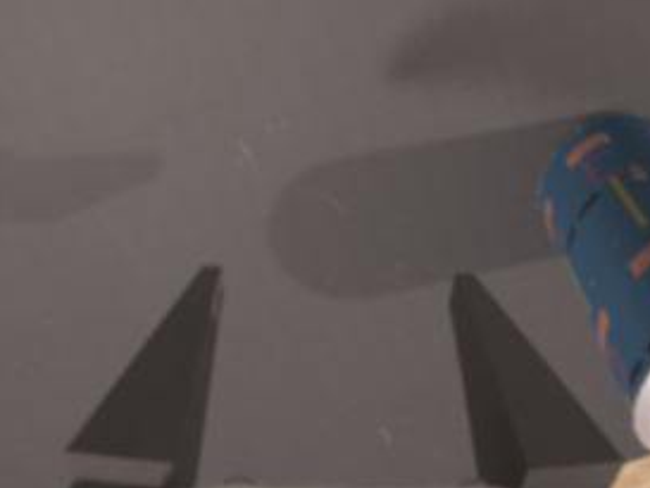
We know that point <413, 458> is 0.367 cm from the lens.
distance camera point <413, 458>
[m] 0.367 cm can't be right. It looks like about 0.367 m.
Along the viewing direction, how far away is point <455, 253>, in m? 0.287 m.
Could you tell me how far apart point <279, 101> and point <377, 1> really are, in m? 0.053 m.
